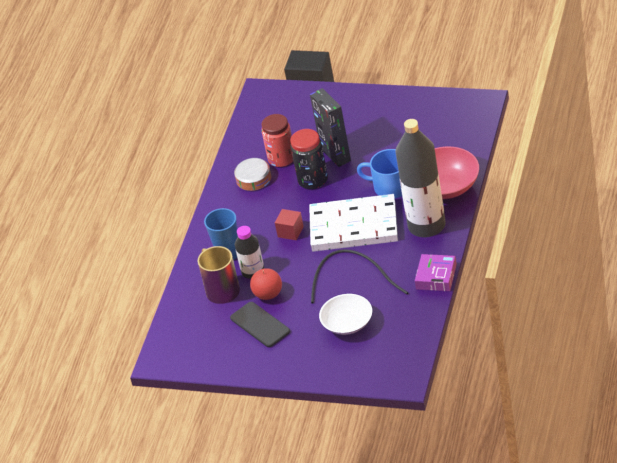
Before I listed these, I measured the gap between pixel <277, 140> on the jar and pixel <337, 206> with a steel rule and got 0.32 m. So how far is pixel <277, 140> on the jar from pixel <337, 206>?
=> 0.32 m.
